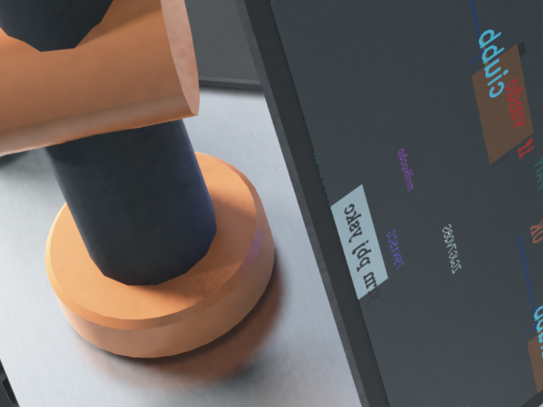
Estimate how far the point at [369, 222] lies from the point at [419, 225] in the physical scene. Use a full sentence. Measured in 3D, the distance from the point at [419, 225] to the point at [369, 222] is 3 centimetres.
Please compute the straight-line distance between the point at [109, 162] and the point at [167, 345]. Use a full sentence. The distance from the point at [109, 162] to the point at [167, 345] is 13 centimetres.
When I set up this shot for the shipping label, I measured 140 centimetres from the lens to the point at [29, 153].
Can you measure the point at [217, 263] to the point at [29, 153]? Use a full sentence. The direct distance between the point at [217, 263] and the point at [29, 153] works out to 18.4 centimetres.
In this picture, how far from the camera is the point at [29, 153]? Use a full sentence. In camera coordinates, the point at [29, 153] has a depth of 140 centimetres.
